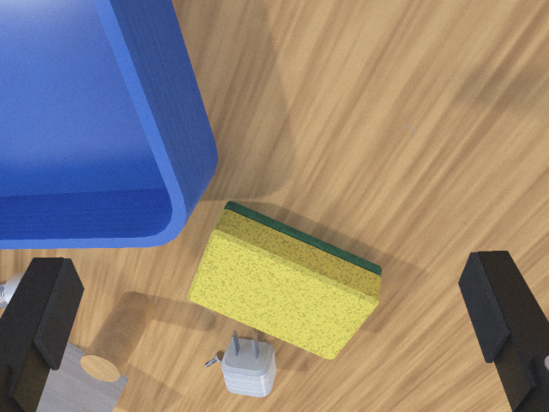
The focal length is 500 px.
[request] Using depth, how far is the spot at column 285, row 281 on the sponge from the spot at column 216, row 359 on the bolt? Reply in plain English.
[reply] Looks like 4.6 in.
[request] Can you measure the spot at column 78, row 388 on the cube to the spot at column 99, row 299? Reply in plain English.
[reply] They're about 3 in apart.
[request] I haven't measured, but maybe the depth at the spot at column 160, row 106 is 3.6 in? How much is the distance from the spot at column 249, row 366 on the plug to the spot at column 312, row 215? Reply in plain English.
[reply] Close to 4.4 in.
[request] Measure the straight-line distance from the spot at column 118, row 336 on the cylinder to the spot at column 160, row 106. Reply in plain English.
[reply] Straight line: 6.3 in.
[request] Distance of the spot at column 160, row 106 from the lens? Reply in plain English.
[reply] It's 7.4 in away.
